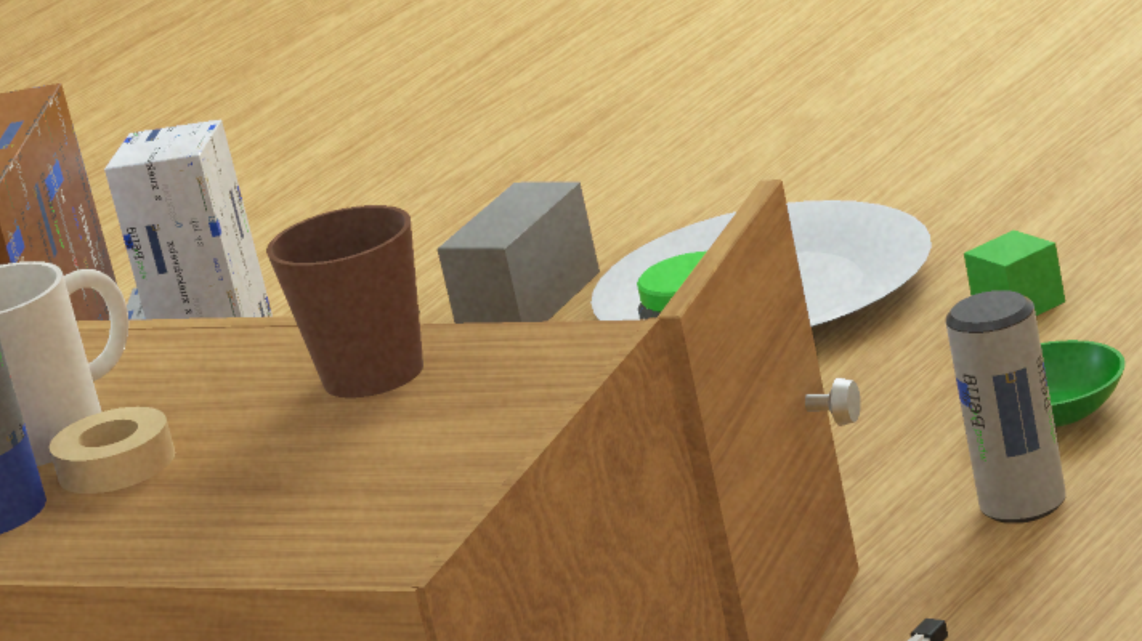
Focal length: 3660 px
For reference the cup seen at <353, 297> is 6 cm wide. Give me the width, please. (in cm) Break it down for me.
Physical size ≈ 6.0 cm (as stated)
No estimate is needed, so the answer is 6.0 cm.
